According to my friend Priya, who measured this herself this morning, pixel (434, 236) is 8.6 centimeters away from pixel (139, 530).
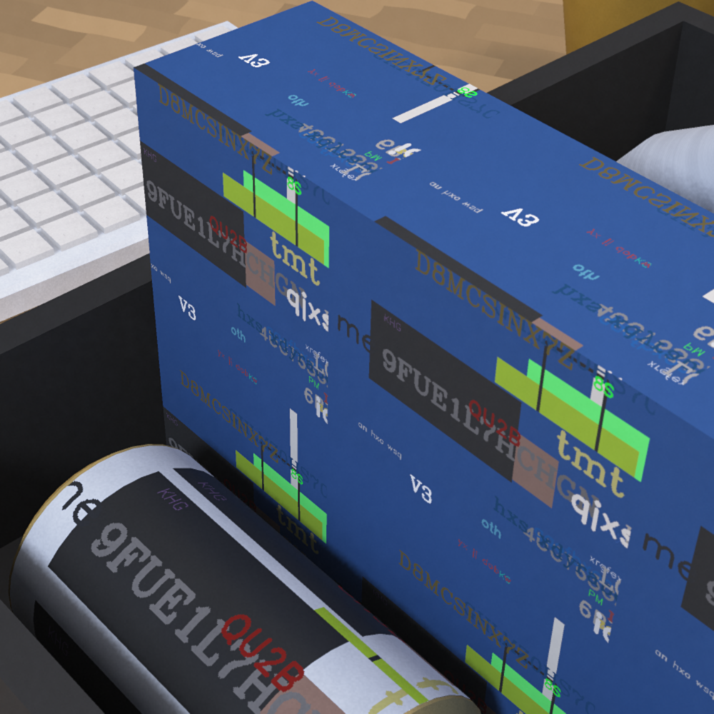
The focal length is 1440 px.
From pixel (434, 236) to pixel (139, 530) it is 8.6 centimeters.
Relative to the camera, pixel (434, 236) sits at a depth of 23.1 centimeters.
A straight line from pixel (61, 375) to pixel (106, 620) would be 7.2 centimeters long.
